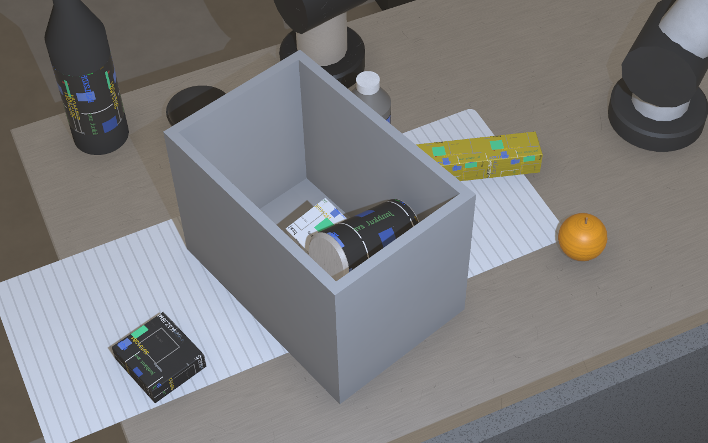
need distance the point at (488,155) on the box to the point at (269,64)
About 0.37m.
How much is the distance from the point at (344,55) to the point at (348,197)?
That's roughly 0.26m.
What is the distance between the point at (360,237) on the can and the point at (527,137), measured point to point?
Estimated: 0.37m.
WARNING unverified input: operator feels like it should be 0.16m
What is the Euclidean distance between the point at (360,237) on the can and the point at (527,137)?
It comes to 0.37m.
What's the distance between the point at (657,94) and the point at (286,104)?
0.48m
